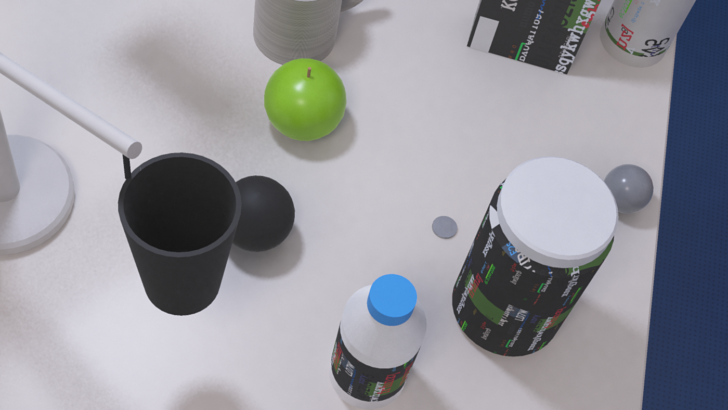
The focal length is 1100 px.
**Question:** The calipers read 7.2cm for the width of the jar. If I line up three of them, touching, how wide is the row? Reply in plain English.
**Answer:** That comes to 21.6cm.

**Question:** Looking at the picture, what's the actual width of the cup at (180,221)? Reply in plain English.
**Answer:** 5.6cm

